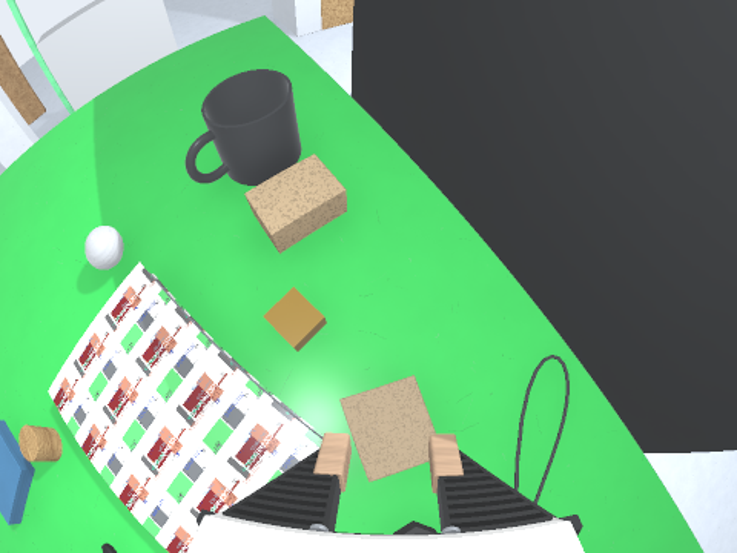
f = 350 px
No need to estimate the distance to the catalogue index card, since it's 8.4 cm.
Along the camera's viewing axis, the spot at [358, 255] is 30 cm out.
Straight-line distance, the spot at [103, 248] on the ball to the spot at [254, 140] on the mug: 17 cm.
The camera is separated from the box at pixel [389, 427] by 23 cm.
